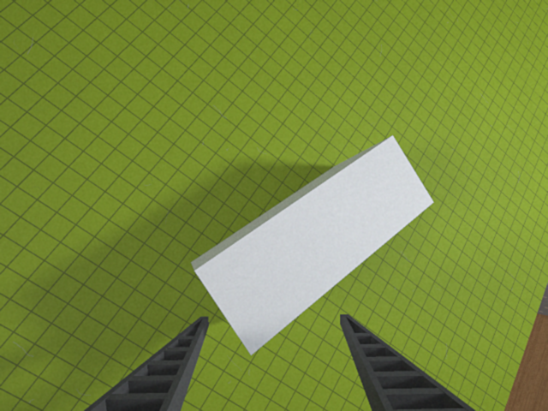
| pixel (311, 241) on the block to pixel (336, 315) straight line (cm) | 10.6 |
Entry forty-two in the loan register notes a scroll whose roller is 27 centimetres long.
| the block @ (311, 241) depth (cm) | 15.8 |
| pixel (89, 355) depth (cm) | 18.5 |
